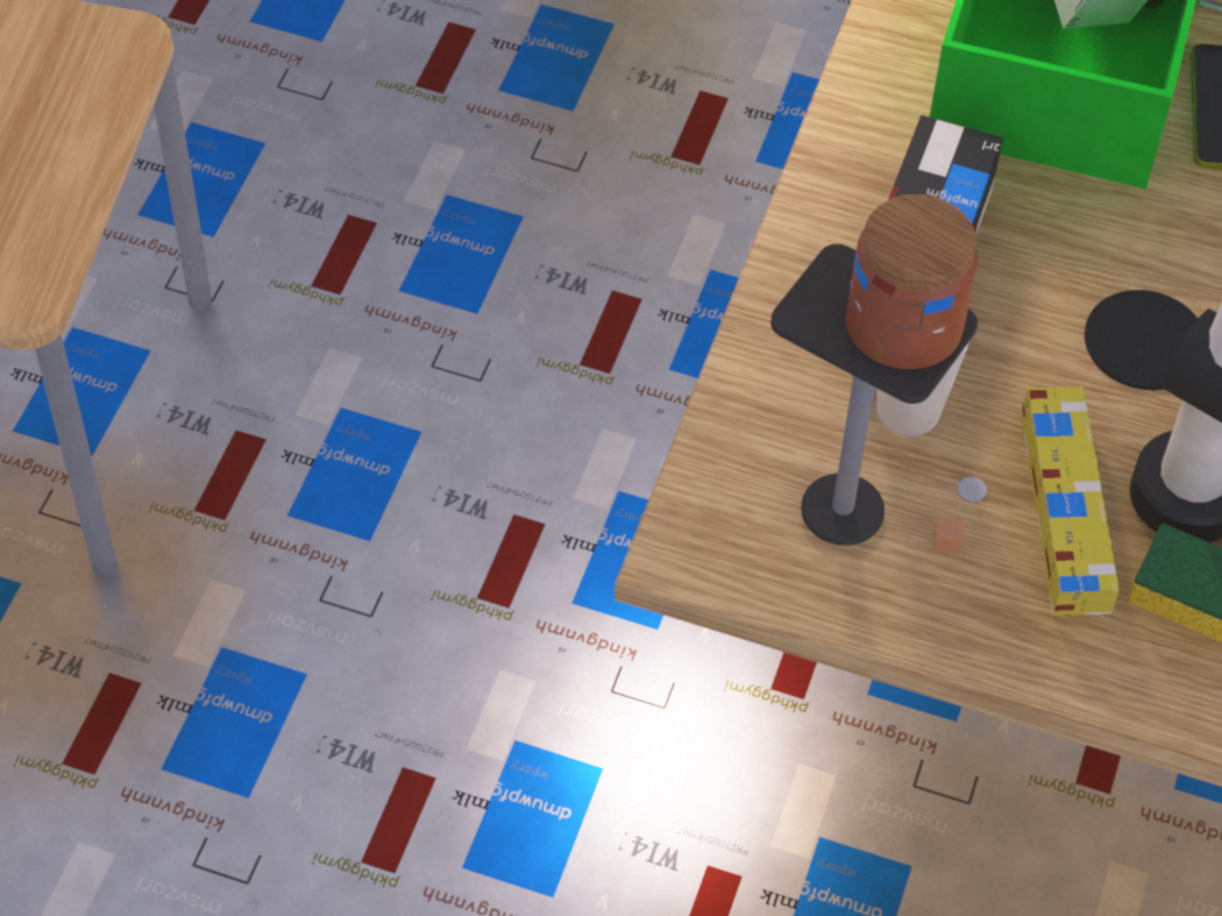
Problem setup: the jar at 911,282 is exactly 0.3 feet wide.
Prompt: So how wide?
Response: That's given as 0.3 feet.

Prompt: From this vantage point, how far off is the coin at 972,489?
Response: 8 feet.

